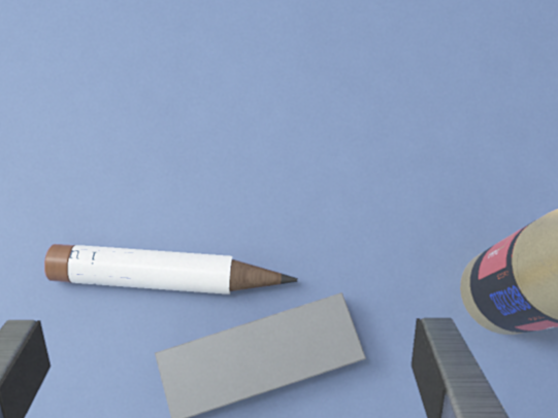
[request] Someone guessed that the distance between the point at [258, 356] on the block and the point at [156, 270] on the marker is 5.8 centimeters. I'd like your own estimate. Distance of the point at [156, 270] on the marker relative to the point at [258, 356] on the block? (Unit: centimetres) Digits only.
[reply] 6.4
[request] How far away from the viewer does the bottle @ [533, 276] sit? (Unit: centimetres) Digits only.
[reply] 21.9
